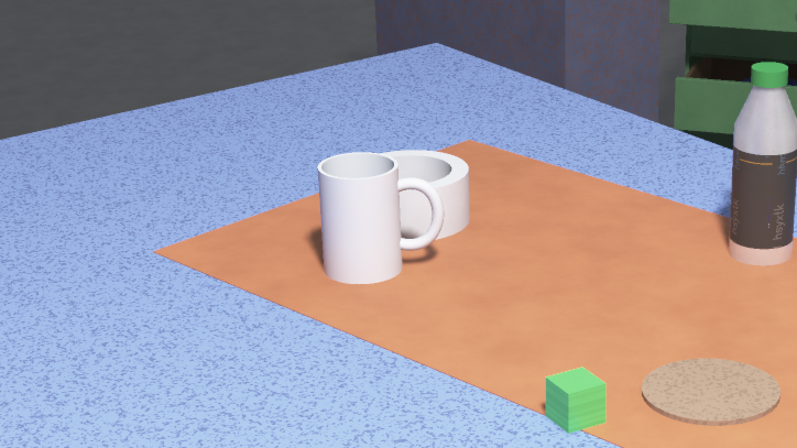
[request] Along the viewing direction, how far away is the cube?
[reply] Approximately 4.1 feet.
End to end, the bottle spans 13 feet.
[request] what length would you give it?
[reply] 13 feet can't be right. It looks like about 0.6 feet.
